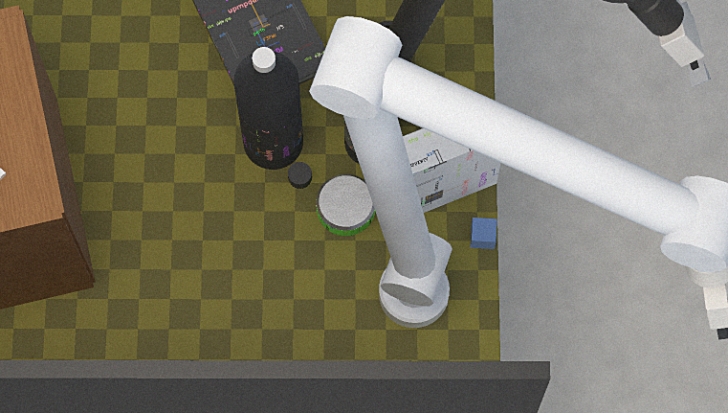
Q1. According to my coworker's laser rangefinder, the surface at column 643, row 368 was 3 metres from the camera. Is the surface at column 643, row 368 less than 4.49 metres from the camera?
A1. yep

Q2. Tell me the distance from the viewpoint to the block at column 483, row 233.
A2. 2.44 metres from the camera.

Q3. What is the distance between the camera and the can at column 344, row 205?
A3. The depth is 2.45 metres.

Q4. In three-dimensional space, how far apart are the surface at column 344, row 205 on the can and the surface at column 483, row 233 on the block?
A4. Straight line: 0.18 metres.

